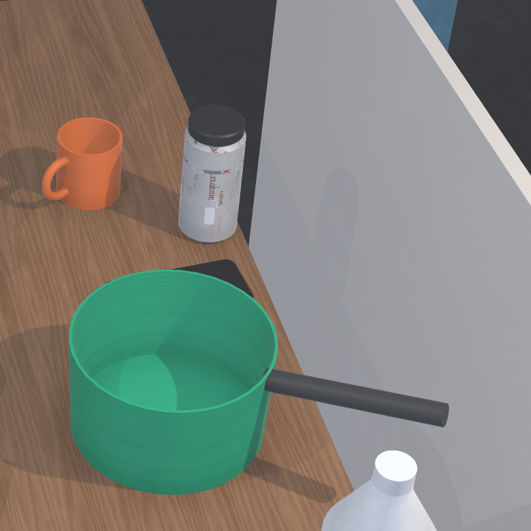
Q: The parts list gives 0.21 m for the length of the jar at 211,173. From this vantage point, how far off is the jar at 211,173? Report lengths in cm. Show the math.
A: True span ≈ 21.0 cm (as stated)
Opposite edges: (204, 242), (218, 105)
Span in pixels = √((218 − 204)² + (242 − 105)²) = 138 px
Focal length ≈ 1600 px
Depth = focal length × true span ÷ span in pixels = 1600 × 21.0 ÷ 138 = 243.5 cm
